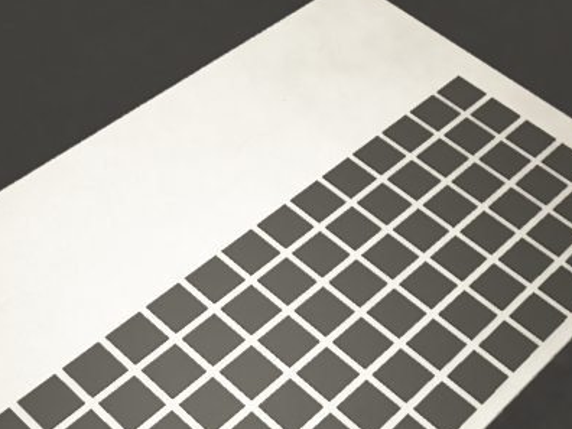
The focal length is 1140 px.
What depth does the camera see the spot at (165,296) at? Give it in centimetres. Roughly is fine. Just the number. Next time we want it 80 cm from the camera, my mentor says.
42
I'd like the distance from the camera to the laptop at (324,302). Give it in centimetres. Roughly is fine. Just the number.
42
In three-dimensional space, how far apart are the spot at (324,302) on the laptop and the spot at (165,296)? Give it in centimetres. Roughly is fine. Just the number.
6
